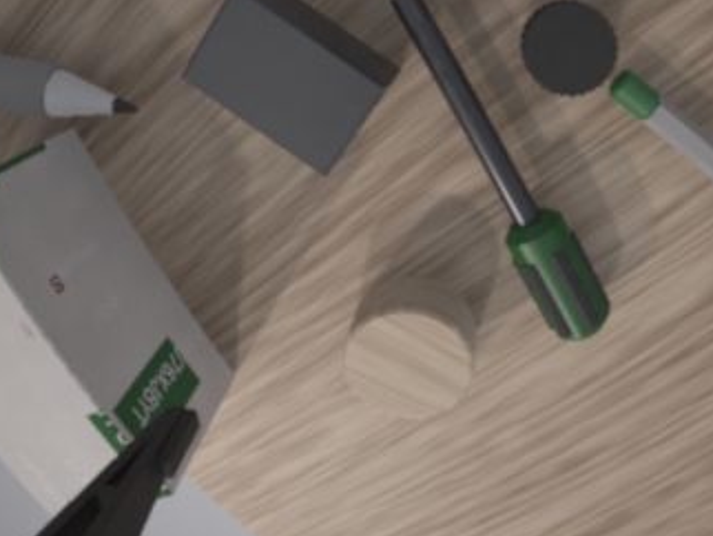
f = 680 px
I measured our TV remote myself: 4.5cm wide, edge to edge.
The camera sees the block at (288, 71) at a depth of 17cm.
